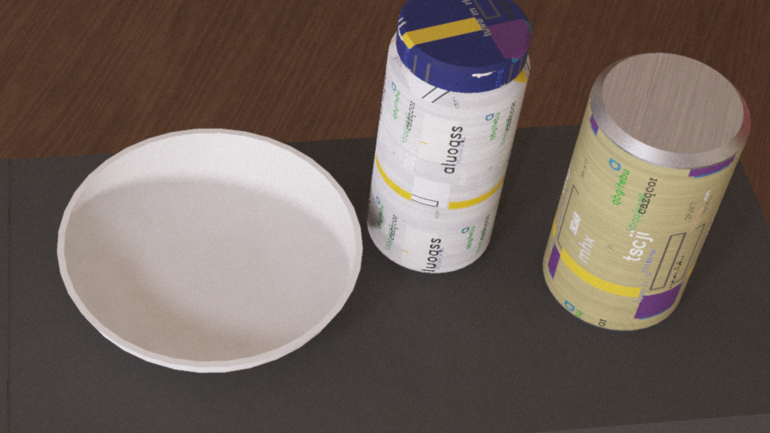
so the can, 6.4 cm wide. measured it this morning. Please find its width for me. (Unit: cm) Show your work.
Actual size ≈ 6.4 cm (given)
Answer: 6.4 cm
